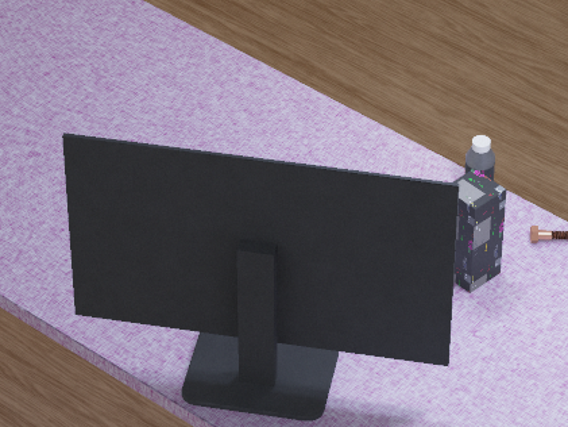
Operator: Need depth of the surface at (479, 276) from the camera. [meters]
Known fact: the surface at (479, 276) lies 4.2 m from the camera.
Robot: 4.2
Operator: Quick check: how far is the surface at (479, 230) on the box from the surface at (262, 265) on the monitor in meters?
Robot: 0.42
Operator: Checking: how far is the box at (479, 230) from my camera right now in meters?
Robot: 4.13
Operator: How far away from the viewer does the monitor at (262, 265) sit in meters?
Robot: 3.88
